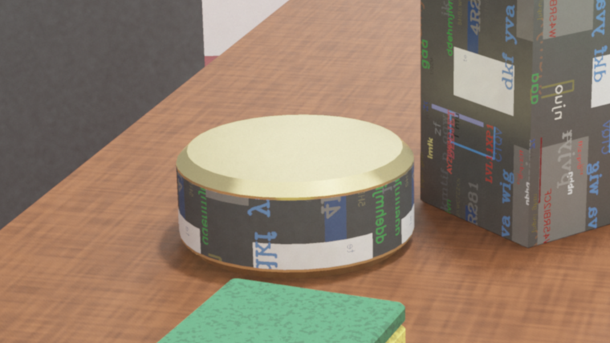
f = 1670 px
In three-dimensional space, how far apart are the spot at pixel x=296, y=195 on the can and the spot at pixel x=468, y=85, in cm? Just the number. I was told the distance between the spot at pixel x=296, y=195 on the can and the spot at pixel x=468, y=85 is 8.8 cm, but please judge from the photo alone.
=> 8.5
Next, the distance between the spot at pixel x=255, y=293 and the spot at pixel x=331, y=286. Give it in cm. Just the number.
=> 7
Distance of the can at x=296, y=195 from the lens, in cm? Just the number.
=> 55.9
